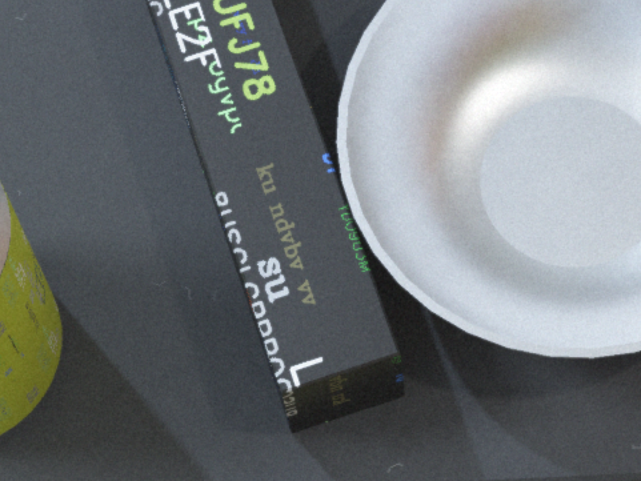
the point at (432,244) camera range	34.3 inches
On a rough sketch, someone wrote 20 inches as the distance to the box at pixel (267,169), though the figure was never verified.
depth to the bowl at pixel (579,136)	35.2 inches
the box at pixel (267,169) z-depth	33.5 inches
